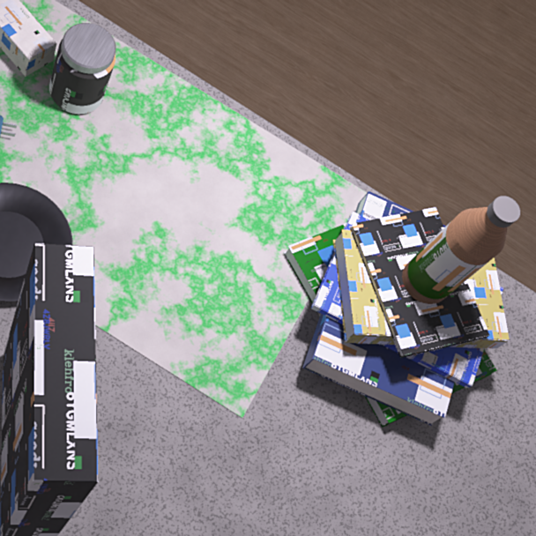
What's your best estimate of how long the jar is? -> About 11.6 centimetres.
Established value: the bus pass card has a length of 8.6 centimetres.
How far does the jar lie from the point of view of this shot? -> About 129.7 centimetres.
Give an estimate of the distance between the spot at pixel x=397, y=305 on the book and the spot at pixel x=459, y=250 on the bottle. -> About 12.5 centimetres.
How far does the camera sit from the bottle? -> About 115 centimetres.
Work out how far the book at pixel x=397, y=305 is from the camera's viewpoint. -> About 125 centimetres.
